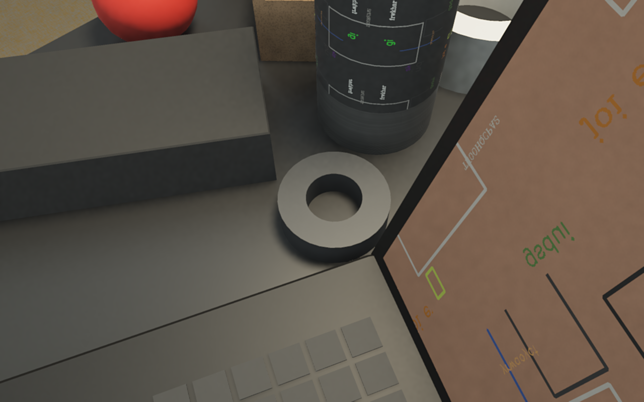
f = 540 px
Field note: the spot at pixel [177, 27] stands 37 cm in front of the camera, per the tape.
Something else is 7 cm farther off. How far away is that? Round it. 44 cm
